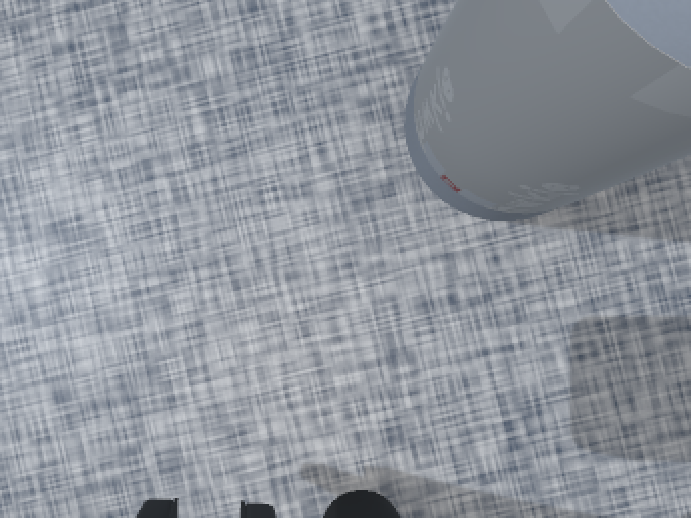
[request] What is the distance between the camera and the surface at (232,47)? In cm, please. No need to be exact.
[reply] Close to 20cm.
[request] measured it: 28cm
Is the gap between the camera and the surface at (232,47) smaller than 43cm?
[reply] yes
